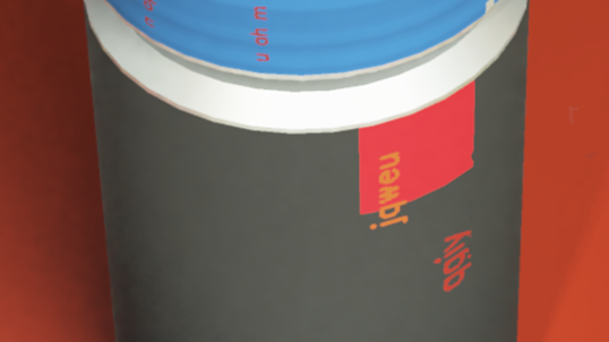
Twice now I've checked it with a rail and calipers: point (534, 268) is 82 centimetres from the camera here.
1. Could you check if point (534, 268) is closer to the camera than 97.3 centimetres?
Yes
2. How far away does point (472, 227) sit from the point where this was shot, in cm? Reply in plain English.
The range from the camera to point (472, 227) is 70.5 centimetres.
